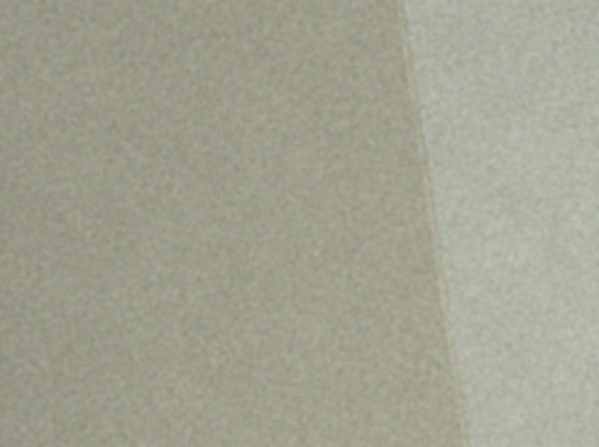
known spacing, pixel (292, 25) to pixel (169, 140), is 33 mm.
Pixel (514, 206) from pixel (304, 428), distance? 782 mm
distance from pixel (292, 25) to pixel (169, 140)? 33 mm
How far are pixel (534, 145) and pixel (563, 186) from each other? 54 mm
